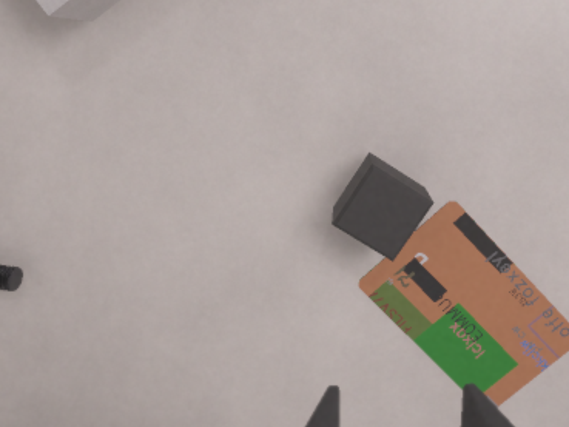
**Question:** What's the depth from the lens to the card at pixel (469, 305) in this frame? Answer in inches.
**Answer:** Approximately 9 in.

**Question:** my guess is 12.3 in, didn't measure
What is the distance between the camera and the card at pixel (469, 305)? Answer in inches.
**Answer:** Maybe 9 in.

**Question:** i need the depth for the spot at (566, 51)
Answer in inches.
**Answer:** It's 7.8 in away.

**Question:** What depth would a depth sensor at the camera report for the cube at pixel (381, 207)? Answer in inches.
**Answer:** Roughly 7.7 in.

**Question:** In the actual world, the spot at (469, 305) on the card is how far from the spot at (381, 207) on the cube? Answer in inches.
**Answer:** I'd say 2.7 in.

